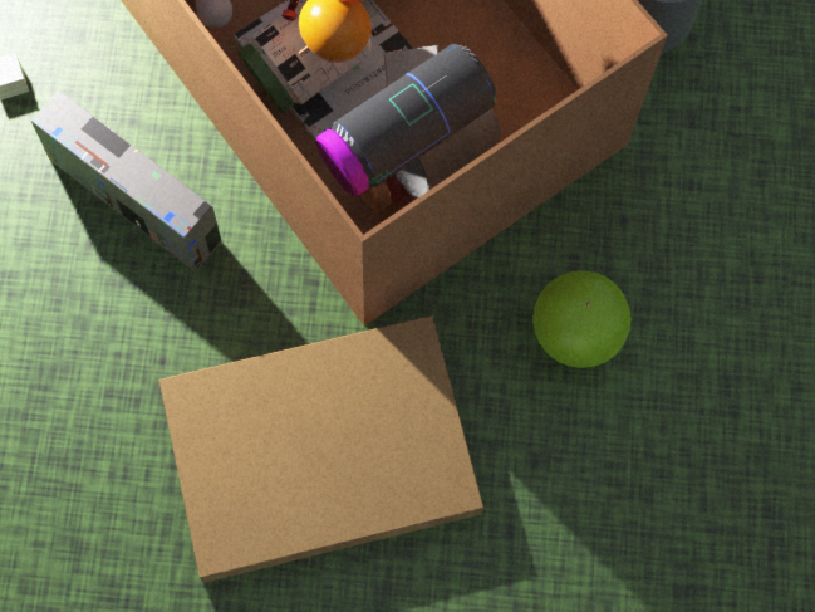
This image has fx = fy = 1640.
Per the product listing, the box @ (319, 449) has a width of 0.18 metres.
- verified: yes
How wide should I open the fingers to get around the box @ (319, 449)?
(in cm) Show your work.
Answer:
Physical size ~ 18.0 cm, as given
Answer: 18.0 cm
